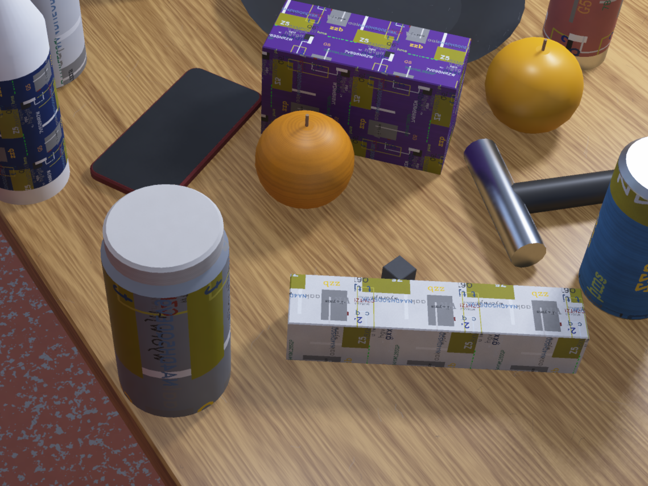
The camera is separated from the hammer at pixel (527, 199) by 81.6 cm.
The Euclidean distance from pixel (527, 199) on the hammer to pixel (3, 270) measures 105.4 cm.
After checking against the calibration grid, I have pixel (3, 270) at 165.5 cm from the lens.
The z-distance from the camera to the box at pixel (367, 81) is 81 cm.
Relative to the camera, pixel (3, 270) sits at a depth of 165.5 cm.
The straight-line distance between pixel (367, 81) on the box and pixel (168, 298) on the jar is 28.1 cm.
